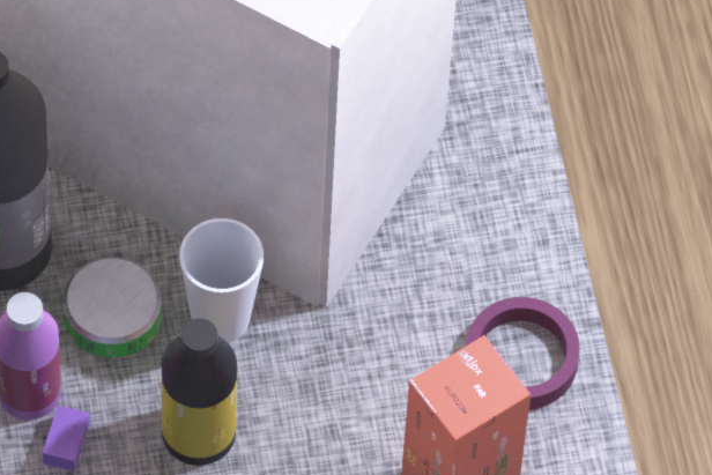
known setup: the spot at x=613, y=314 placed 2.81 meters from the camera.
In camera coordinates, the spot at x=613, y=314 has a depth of 2.81 meters.
